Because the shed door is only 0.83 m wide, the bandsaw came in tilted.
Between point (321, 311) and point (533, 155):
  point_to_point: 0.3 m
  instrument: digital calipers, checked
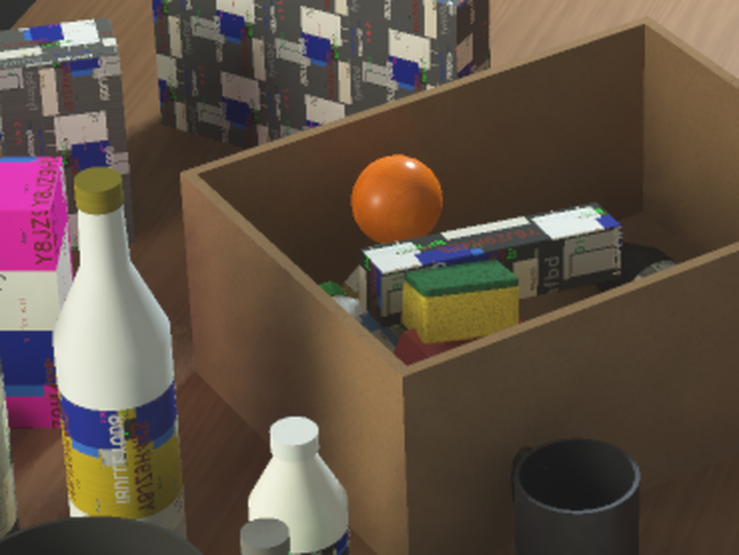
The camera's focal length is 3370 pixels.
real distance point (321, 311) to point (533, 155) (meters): 0.3
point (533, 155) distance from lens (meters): 2.1
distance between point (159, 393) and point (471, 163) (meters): 0.4
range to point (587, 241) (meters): 2
